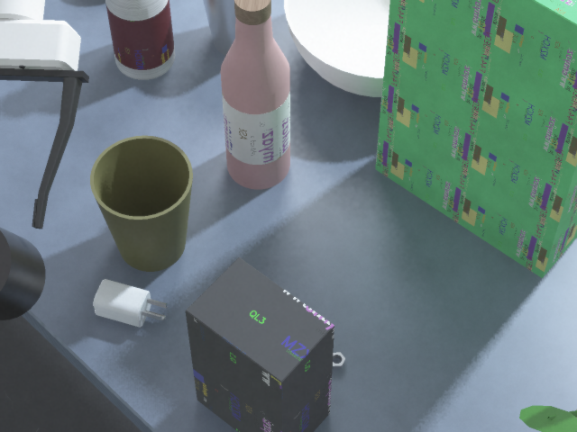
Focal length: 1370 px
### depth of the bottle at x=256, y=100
About 1168 millimeters

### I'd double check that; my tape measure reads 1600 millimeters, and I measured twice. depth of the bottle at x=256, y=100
1600 millimeters

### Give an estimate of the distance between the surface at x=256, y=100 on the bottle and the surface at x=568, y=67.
About 389 millimeters

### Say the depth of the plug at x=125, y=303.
About 1618 millimeters

